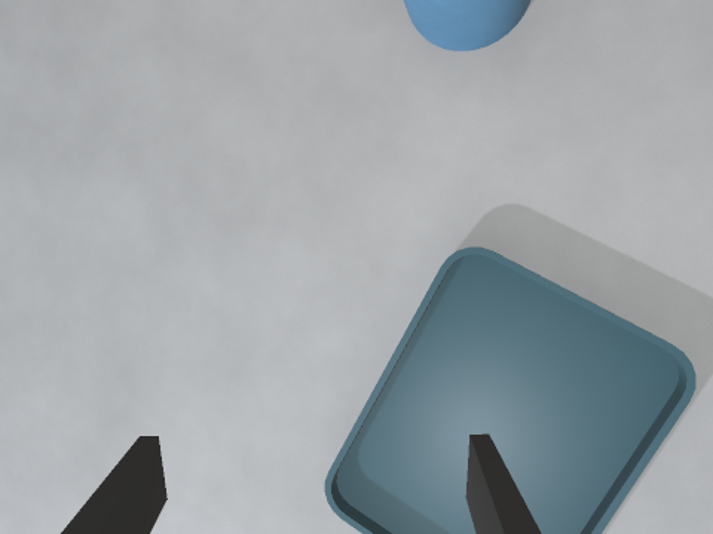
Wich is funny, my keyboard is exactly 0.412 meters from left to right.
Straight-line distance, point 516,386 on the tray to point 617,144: 0.134 meters.
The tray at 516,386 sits 0.266 meters from the camera.
